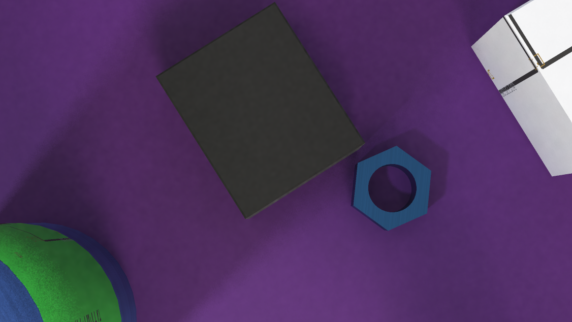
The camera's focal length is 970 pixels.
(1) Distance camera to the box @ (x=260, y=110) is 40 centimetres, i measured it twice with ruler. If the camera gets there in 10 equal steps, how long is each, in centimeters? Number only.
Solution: 4
